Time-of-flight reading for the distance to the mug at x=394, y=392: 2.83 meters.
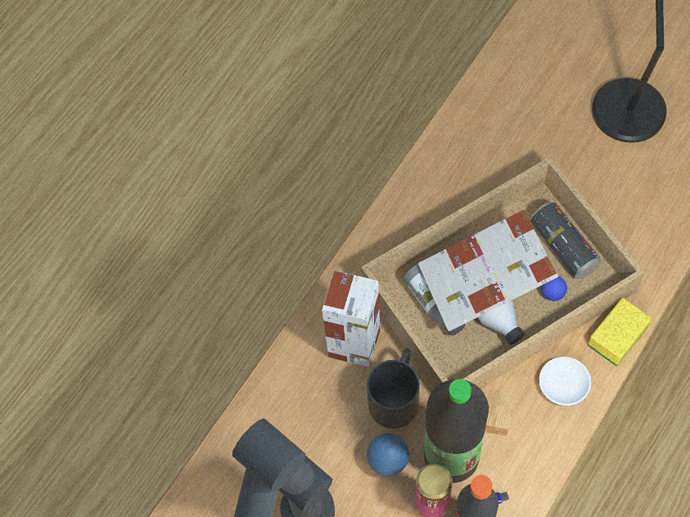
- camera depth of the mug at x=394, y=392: 2.83 meters
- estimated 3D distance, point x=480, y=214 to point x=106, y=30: 2.04 meters
